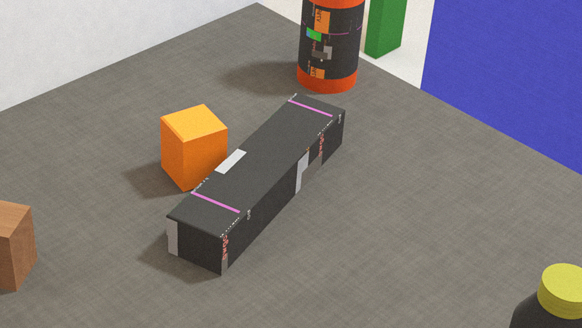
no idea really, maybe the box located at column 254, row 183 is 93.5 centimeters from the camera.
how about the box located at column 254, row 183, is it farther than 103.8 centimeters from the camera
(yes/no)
No.
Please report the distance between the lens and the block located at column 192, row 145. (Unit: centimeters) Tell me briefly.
About 73.3 centimeters from the camera.
